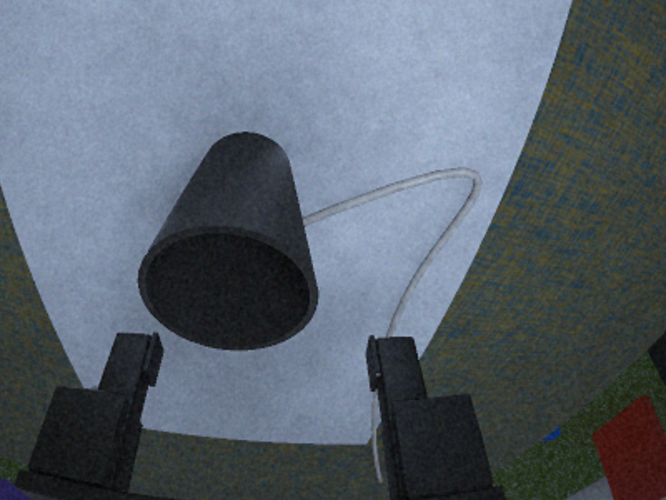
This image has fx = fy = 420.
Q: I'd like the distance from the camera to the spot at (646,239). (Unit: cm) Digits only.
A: 27.5
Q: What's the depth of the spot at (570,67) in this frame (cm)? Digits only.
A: 18.5
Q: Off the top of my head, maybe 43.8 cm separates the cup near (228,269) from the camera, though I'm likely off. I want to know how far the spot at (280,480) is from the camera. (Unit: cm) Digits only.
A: 54
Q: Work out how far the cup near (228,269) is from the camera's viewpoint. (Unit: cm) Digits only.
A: 19.3
